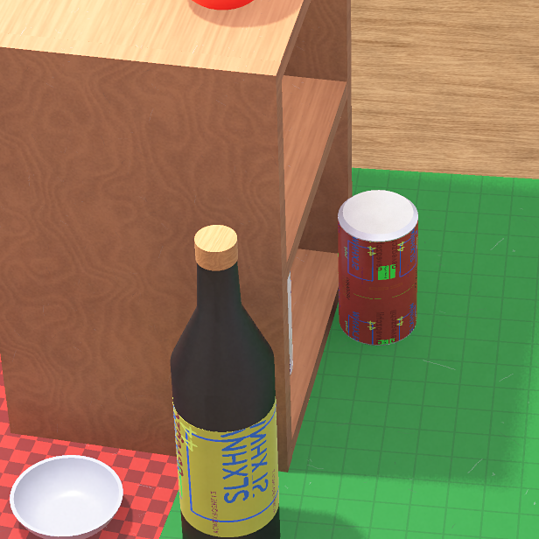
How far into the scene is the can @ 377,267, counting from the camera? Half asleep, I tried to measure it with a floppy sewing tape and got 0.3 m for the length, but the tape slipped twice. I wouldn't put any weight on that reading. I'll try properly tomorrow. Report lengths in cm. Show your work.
Real size: about 13.3 cm
Edge pixels: (378, 190), (378, 345)
Apparent size = 345 - 190 = 155 px
Focal length: about 2400 px
Distance from the camera = focal length * real size / apparent size = 2400 * 13.3 / 155 = 205.9 cm
